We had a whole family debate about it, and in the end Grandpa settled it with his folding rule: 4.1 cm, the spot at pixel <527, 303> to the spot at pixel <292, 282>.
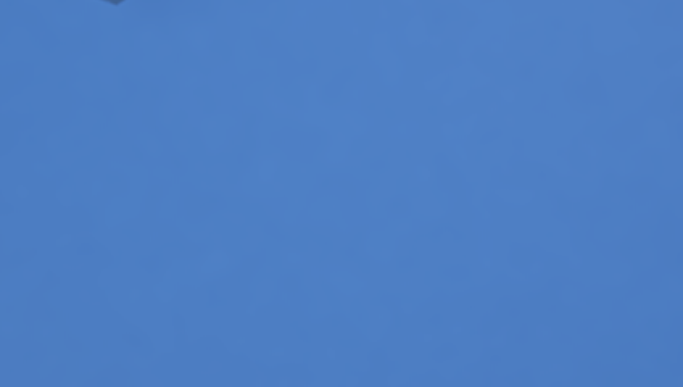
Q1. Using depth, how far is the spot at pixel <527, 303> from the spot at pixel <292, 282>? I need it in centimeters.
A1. 4.1

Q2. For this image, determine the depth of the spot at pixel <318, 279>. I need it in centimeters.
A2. 16.5

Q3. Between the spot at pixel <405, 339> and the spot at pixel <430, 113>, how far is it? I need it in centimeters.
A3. 4.1

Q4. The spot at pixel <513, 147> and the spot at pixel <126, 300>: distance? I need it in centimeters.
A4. 7.4

